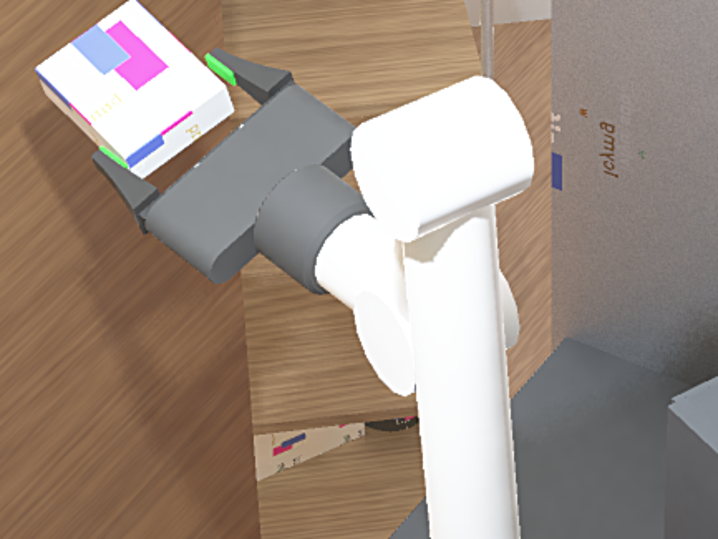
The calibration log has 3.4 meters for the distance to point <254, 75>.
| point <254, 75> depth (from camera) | 3.4 meters. |
